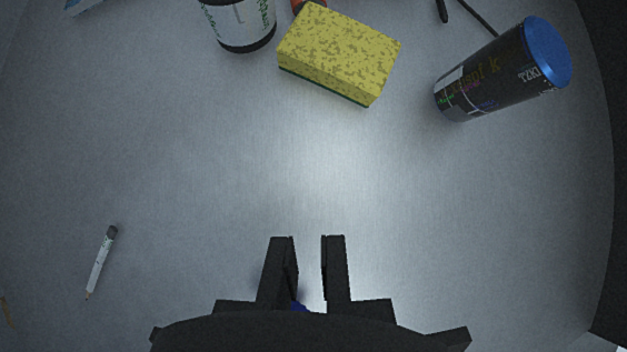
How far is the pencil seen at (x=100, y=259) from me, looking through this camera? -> 197 millimeters.
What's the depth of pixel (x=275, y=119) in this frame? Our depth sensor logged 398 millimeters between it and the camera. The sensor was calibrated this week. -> 398 millimeters.
